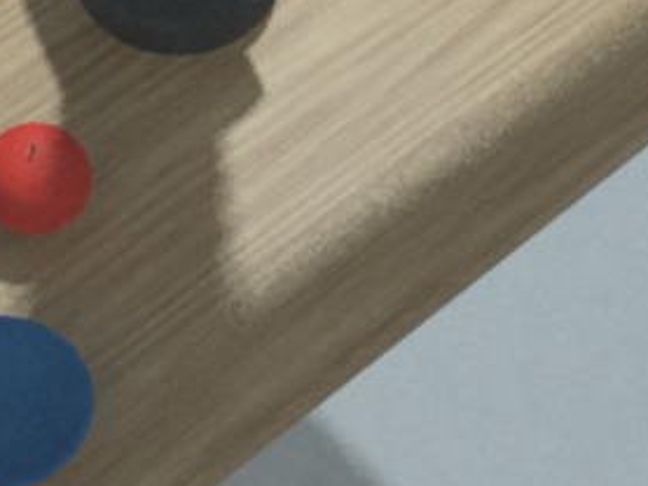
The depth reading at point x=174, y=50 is 1.6 m.
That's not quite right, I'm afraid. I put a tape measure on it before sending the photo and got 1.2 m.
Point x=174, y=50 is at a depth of 1.2 m.
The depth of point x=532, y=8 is 1.2 m.
